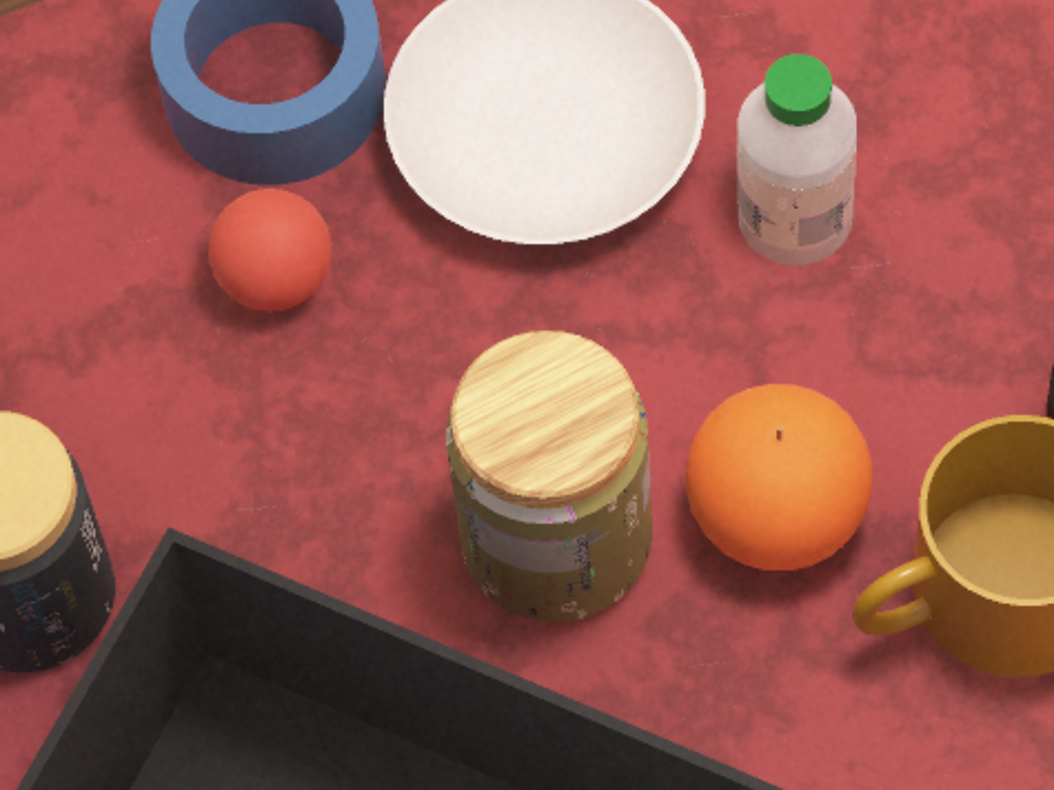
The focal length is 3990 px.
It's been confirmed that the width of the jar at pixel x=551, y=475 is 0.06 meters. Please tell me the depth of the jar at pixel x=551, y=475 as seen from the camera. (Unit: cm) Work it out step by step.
Physical size ≈ 6.0 cm (as stated)
Opposite edges: (453, 481), (648, 470)
Size in pixels = sqrt((648 - 453)^2 + (481 - 470)^2) = 195 px
Depth = focal length * physical size / size in pixels = 3990 * 6.0 / 195 = 122.8 cm
